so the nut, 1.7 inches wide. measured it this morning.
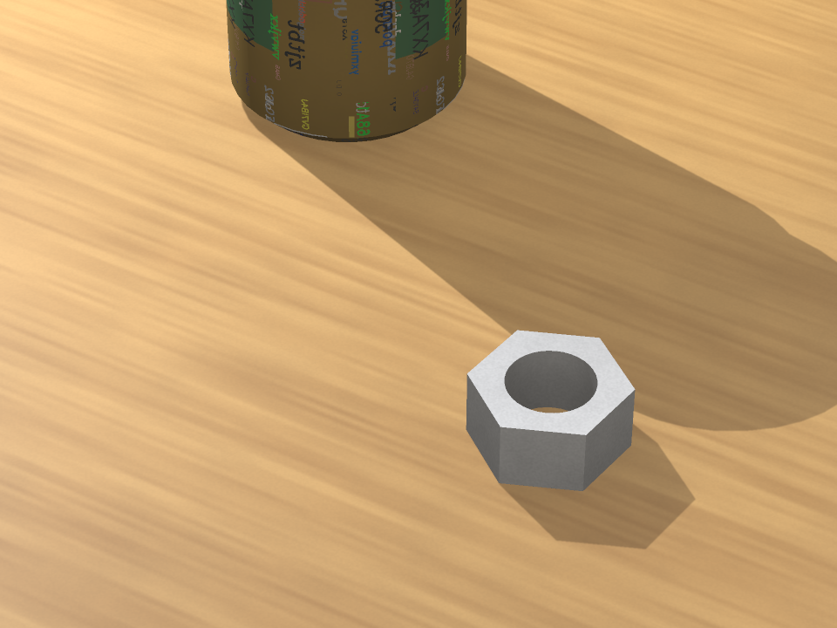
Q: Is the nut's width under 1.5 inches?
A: No
